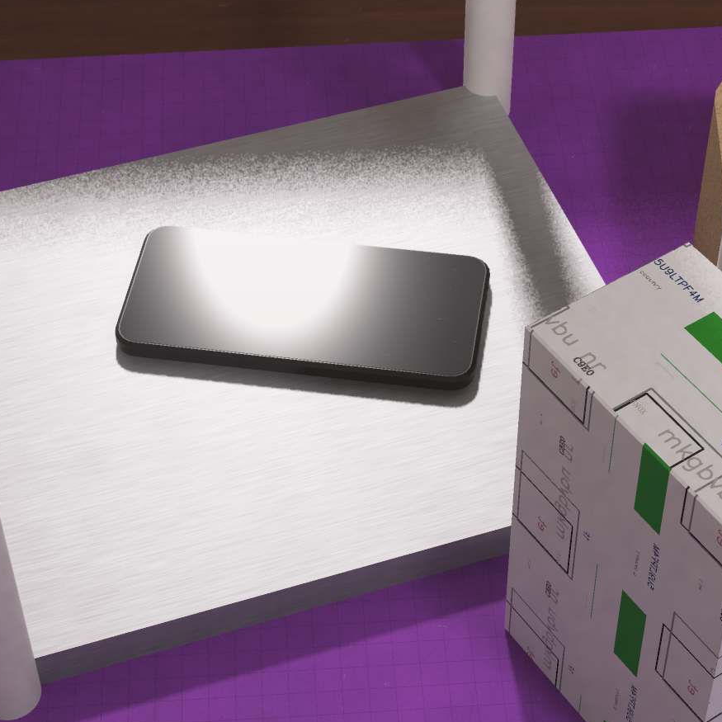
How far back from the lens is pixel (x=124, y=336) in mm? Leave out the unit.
774

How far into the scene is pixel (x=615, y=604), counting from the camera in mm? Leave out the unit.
623

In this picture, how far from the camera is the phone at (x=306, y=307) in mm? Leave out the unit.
783

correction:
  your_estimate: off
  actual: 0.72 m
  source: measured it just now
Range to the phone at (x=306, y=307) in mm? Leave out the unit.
720

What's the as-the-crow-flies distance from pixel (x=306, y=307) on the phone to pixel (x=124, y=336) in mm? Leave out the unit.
66

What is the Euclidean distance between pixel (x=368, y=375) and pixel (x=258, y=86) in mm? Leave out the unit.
187

